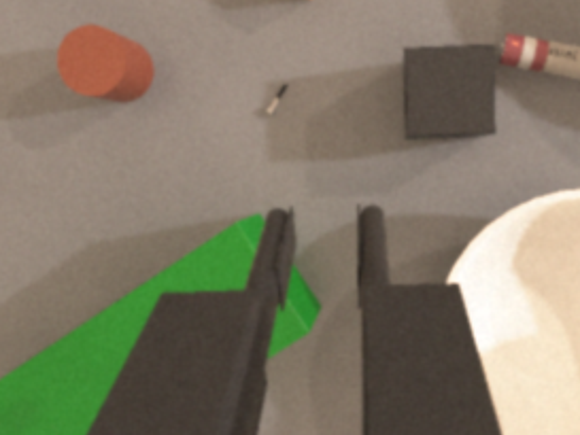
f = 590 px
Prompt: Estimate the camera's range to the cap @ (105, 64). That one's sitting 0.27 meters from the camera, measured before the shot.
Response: 0.27 meters

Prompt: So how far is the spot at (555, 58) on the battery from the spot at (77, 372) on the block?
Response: approximately 0.253 meters

